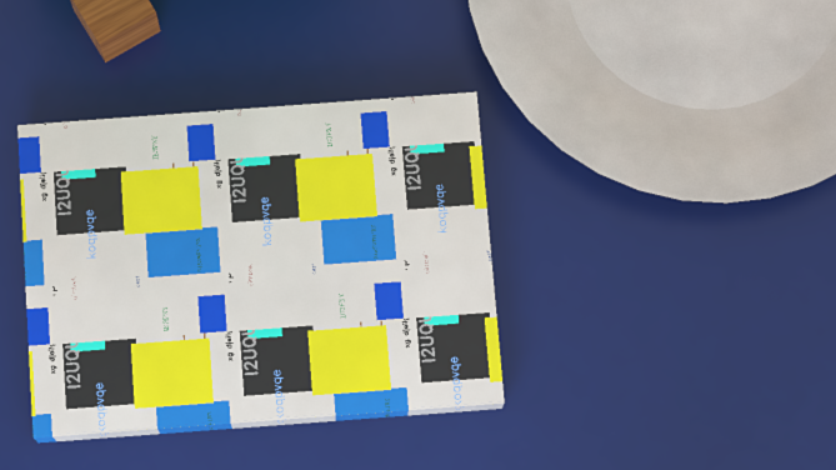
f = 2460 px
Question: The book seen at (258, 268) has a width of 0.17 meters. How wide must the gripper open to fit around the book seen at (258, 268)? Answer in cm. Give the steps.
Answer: Real span = 17.0 cm (as stated)
So the width is 17.0 cm.
